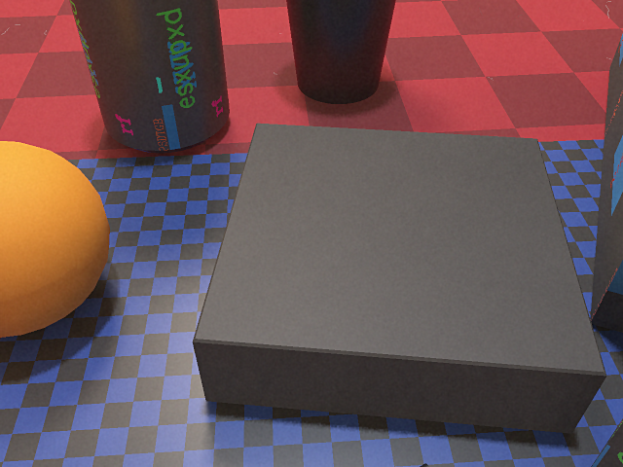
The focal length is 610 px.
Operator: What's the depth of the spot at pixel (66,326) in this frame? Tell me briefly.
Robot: It's 23.5 cm away.
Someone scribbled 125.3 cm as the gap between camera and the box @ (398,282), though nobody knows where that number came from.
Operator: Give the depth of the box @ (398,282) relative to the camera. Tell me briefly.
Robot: It's about 20.3 cm away.
